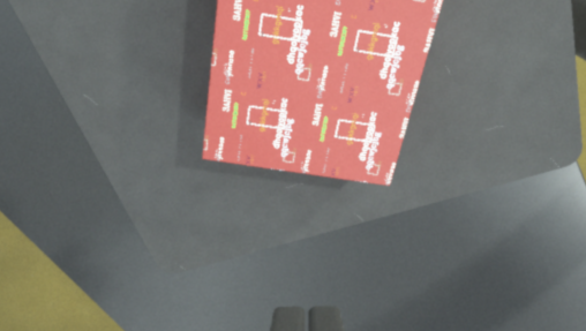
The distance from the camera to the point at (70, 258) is 22 in.
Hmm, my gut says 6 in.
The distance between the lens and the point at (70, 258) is 22 in.
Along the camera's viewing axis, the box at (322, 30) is 15 in out.
